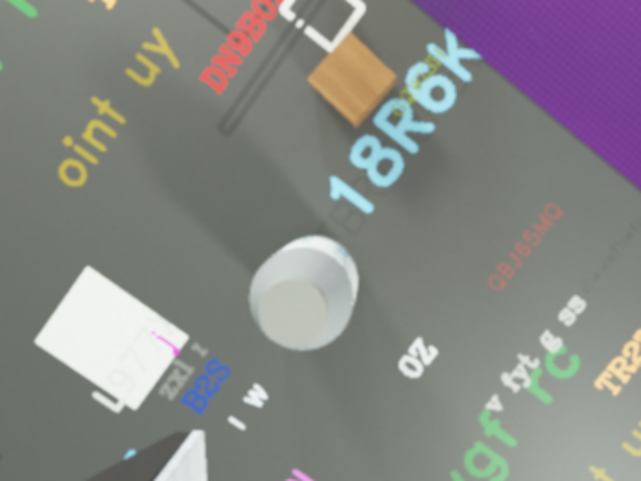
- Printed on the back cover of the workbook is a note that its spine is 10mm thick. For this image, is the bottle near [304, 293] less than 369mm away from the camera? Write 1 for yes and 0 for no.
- 1
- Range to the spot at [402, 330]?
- Approx. 419mm.
